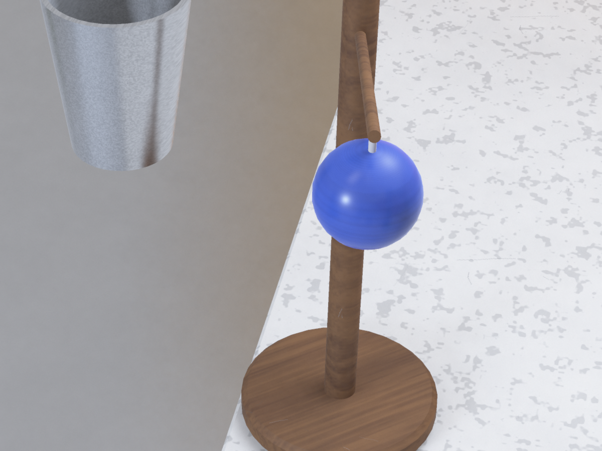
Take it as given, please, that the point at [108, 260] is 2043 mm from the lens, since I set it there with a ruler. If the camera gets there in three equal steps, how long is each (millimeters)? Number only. 681
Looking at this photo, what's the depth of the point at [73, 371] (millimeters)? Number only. 1899
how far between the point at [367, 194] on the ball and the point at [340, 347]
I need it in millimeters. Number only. 258
